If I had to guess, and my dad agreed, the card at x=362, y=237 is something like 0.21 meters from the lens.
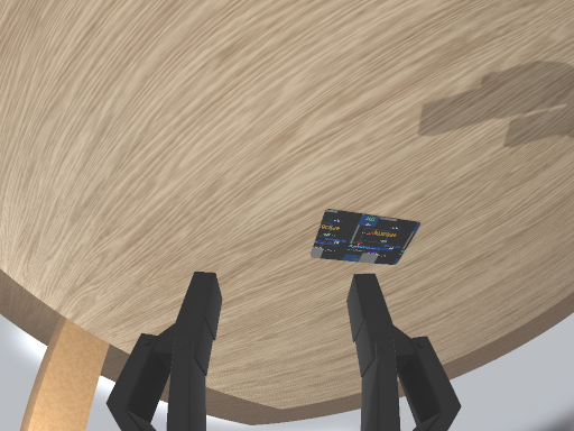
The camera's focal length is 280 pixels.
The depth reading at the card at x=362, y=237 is 0.231 meters.
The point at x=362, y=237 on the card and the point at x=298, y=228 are 0.055 meters apart.
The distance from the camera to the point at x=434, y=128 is 0.169 meters.
